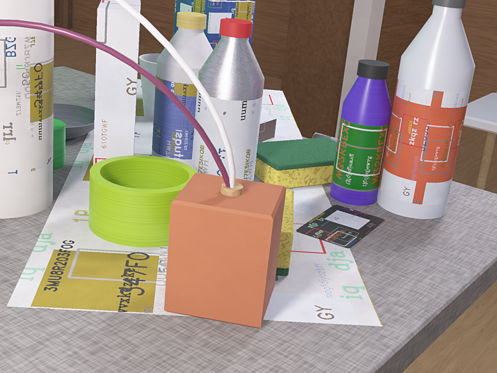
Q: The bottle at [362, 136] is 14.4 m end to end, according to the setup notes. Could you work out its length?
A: About 14.4 cm, going by the photo. Is 14.4 m a typo?
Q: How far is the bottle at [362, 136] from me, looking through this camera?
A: About 73 cm.
